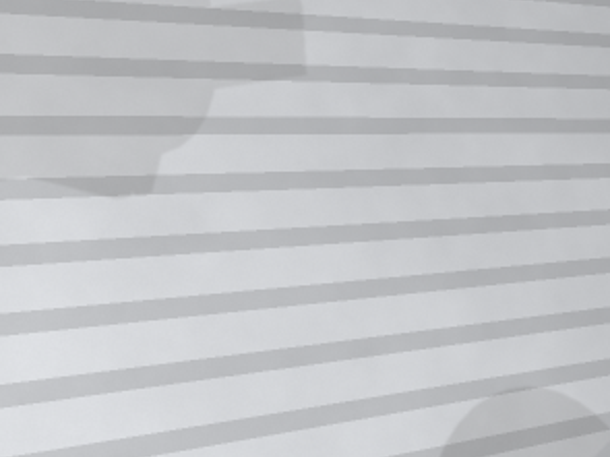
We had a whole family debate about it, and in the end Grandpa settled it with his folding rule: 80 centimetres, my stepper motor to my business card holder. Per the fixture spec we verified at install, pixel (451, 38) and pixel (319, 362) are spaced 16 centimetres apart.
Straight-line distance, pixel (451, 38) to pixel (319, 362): 16 centimetres.
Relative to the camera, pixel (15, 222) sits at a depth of 28.4 centimetres.
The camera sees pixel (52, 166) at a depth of 29.6 centimetres.
